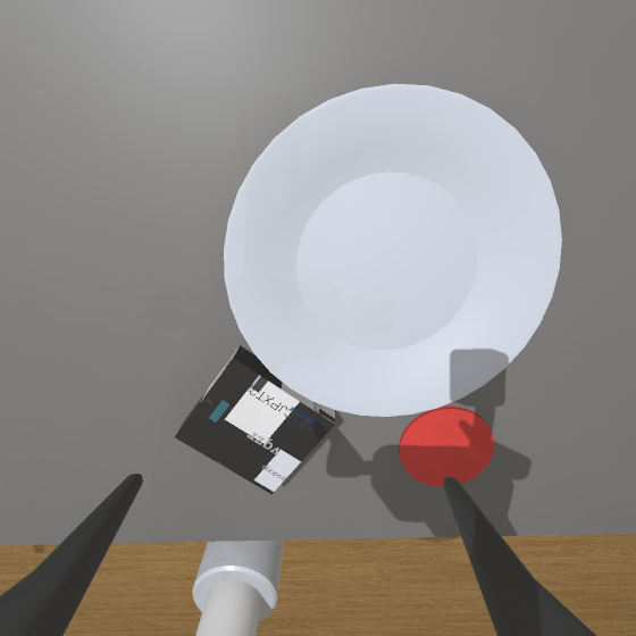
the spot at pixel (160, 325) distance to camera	33 centimeters
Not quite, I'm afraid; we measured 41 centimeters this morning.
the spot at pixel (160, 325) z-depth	41 centimeters
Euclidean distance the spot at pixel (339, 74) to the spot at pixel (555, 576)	247 centimeters
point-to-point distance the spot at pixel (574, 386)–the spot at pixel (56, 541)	66 centimeters
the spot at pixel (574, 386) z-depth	42 centimeters
